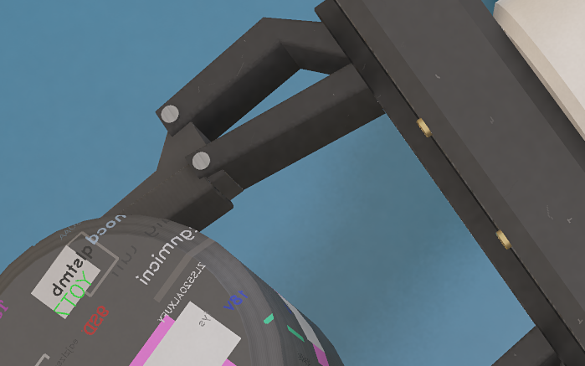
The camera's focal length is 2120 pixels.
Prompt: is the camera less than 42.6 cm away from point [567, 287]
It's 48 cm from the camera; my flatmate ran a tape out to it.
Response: No.

